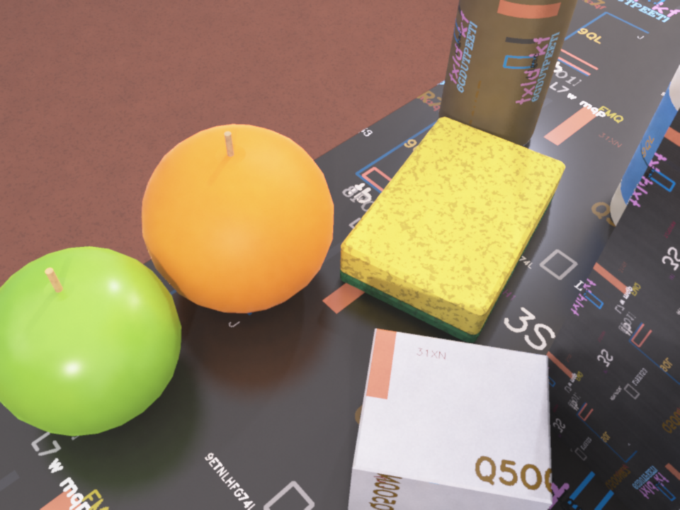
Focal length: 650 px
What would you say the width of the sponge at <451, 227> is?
0.068 m

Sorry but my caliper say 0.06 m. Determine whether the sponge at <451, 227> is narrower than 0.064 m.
Yes

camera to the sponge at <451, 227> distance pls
0.255 m

